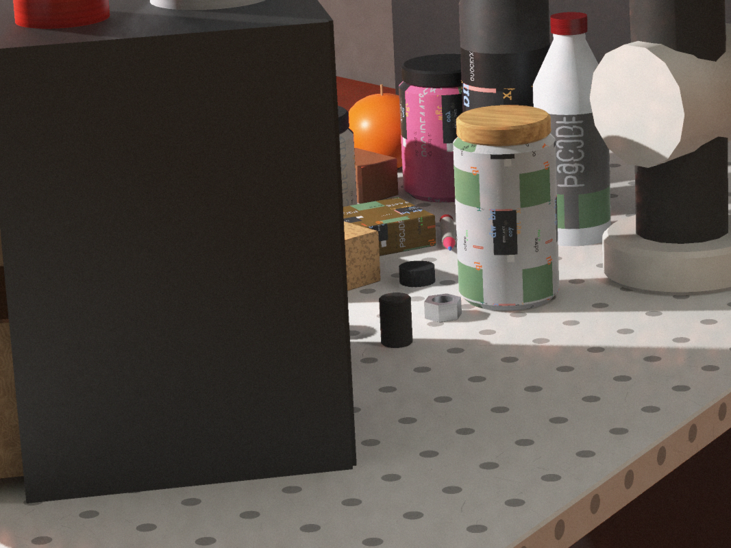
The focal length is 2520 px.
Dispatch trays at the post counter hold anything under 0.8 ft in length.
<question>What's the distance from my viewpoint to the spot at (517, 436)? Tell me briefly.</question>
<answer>Approximately 5.5 ft.</answer>
